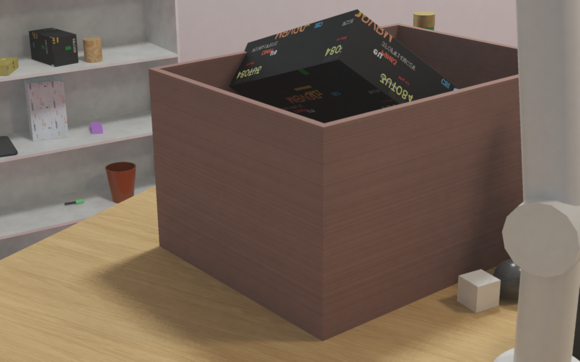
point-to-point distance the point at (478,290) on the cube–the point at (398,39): 45 centimeters
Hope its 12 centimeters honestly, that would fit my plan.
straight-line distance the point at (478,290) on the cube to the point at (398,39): 45 centimeters
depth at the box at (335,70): 100 centimeters
